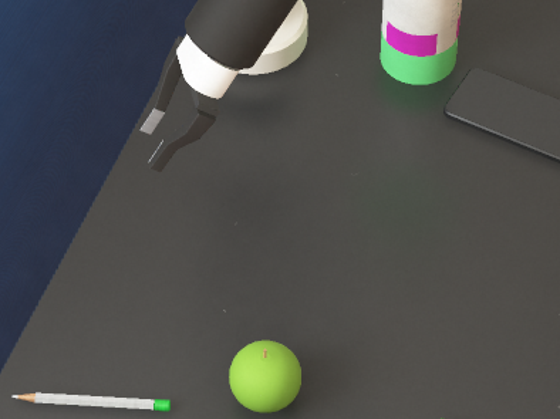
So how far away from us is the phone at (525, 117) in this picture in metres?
1.97 metres
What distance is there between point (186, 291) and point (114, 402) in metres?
0.14 metres
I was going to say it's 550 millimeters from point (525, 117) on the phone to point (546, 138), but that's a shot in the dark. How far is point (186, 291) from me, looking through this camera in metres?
1.85 metres
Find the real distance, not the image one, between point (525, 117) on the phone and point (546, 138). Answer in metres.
0.03 metres
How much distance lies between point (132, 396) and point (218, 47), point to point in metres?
0.39 metres
